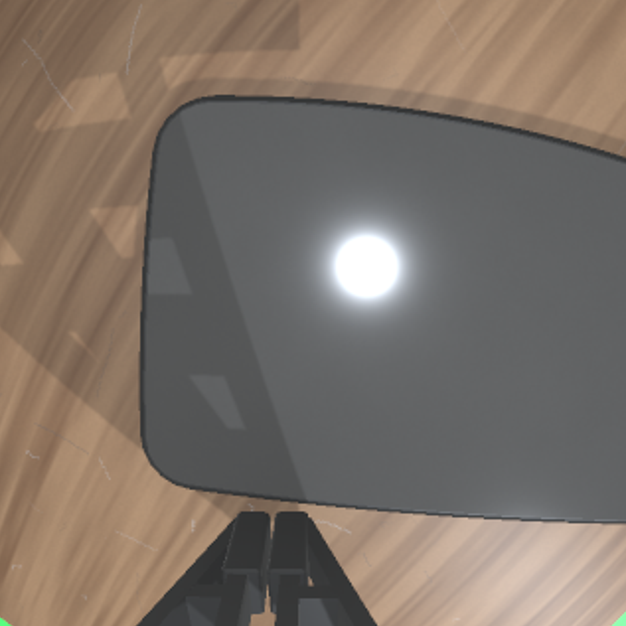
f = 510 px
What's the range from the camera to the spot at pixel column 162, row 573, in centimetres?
10.7
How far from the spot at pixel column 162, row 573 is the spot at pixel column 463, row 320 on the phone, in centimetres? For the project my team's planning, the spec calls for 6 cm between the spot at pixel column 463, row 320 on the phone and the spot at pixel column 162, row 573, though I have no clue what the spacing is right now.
9.1
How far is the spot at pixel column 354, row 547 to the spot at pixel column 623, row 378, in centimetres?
6.9
